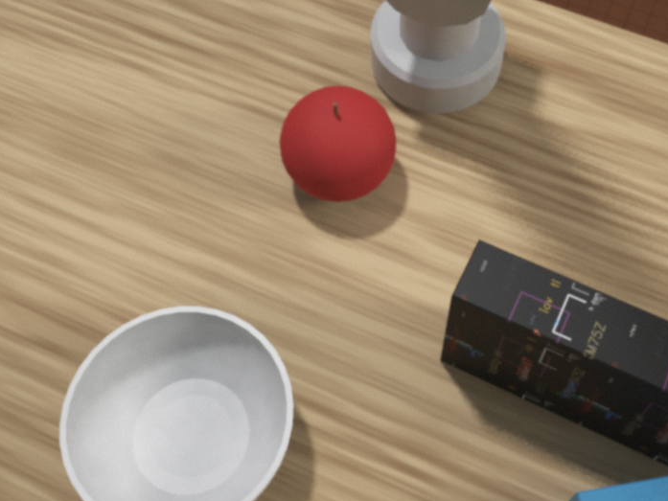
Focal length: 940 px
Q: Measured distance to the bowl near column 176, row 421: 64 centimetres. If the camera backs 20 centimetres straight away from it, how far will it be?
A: That would be 84 centimetres.
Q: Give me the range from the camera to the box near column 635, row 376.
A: The camera is 52.4 centimetres from the box near column 635, row 376.
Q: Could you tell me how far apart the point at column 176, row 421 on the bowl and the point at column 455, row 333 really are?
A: Straight line: 19.5 centimetres.
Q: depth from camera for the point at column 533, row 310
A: 54.3 centimetres from the camera.
